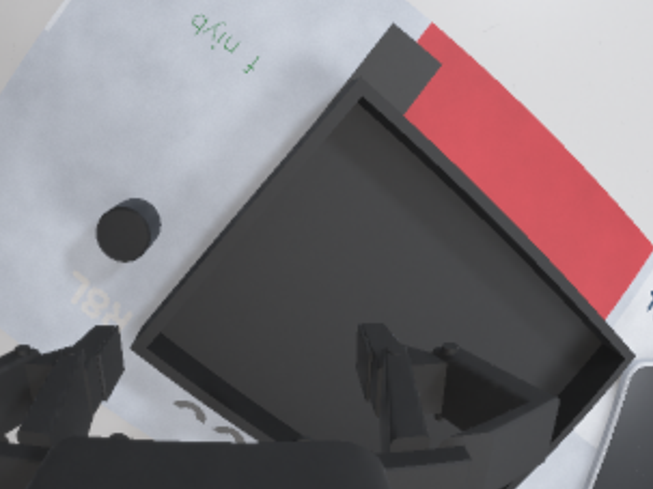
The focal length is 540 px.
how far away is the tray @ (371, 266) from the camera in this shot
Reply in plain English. Maybe 0.249 m.
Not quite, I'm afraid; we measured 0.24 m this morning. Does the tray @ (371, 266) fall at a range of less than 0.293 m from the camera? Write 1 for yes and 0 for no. 1
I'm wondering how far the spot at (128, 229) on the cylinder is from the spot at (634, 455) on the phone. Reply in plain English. Straight line: 0.316 m.
